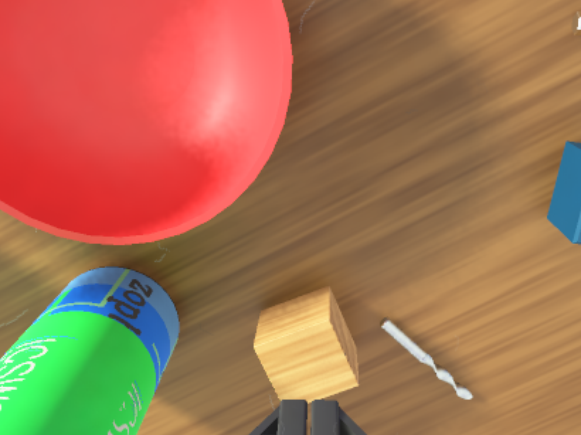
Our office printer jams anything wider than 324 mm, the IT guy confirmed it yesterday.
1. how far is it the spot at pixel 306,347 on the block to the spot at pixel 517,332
around 100 mm
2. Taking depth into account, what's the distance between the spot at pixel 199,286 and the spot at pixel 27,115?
around 96 mm
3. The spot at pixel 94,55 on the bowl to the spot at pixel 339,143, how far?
around 100 mm
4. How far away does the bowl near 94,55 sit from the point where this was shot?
around 259 mm
